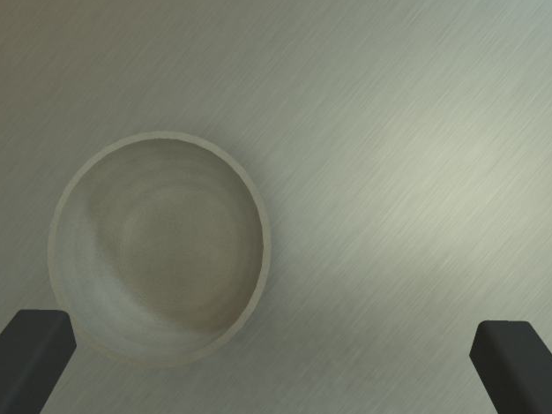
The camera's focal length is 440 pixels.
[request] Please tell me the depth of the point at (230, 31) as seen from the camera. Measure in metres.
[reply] ~0.21m
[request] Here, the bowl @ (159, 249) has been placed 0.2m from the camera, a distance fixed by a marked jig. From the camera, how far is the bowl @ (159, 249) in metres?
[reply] 0.2m
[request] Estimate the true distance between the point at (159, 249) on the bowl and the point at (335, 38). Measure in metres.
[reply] ~0.125m
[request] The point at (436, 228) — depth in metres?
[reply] ~0.187m
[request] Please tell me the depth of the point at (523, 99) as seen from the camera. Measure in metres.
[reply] ~0.187m
